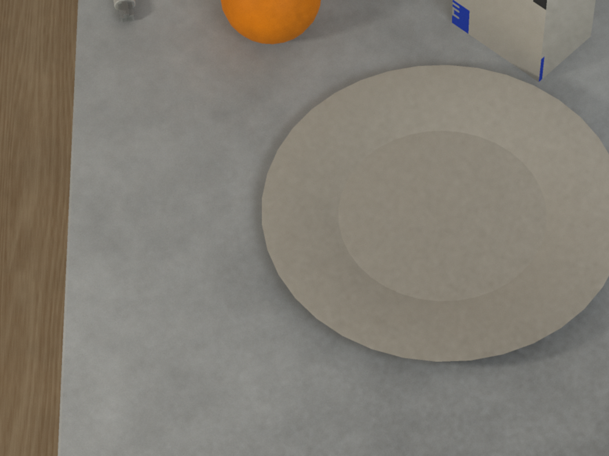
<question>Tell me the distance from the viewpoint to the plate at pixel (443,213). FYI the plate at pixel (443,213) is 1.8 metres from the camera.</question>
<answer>1.8 metres</answer>
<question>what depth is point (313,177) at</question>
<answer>about 1.82 metres</answer>
